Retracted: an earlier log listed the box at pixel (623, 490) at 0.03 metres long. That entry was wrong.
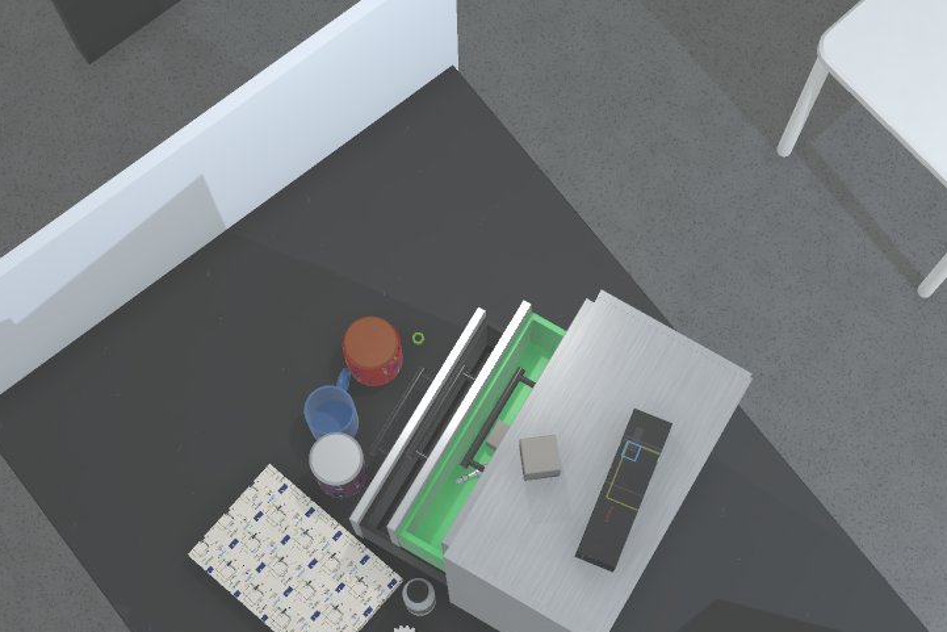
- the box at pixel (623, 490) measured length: 0.18 metres
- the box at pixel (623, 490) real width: 0.05 metres
